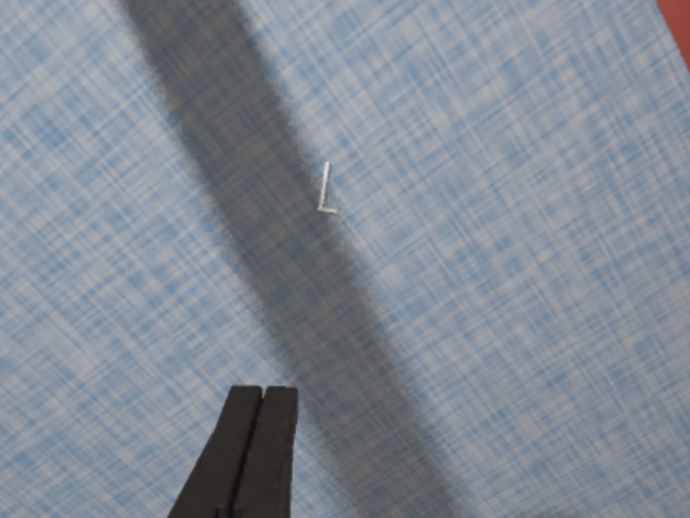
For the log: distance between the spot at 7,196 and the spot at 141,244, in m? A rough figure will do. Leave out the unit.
0.1
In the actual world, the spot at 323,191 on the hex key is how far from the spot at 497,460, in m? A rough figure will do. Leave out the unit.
0.28
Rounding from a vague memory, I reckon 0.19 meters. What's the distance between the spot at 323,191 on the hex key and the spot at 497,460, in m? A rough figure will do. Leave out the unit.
0.28
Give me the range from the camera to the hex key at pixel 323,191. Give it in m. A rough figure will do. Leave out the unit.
0.38
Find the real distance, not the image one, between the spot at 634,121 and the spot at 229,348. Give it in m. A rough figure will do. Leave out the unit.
0.34
